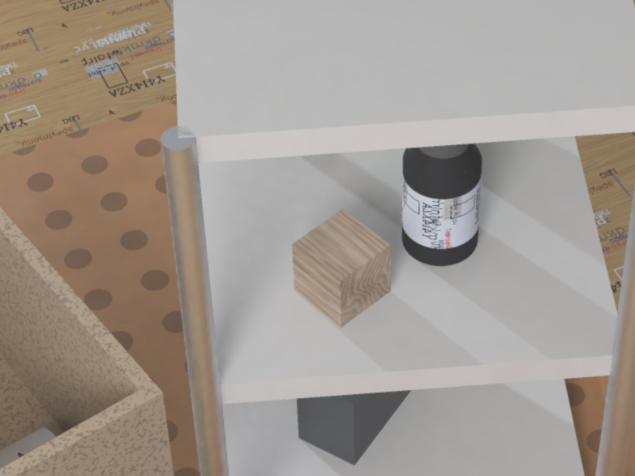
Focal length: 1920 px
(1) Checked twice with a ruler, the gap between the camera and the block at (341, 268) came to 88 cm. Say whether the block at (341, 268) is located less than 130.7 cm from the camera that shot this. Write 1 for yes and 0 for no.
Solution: 1
